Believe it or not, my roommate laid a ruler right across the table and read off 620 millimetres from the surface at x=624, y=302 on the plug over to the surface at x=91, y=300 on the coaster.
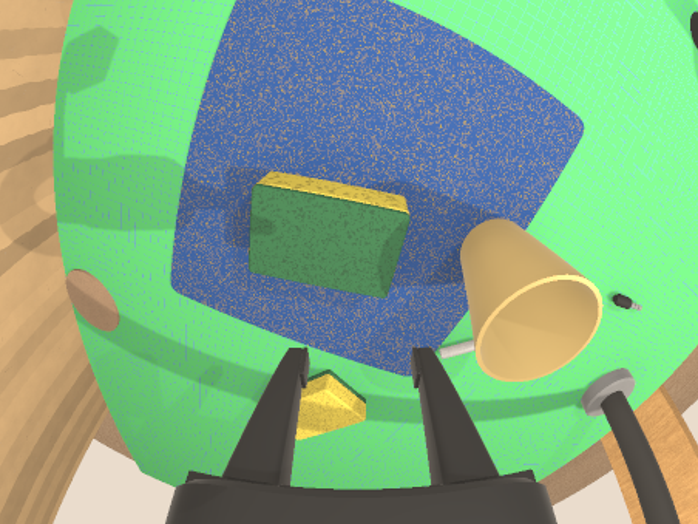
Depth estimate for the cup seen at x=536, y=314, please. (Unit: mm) 212 millimetres
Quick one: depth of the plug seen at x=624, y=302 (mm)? 252 millimetres
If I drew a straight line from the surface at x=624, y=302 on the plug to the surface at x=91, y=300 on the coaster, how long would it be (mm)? 620 millimetres
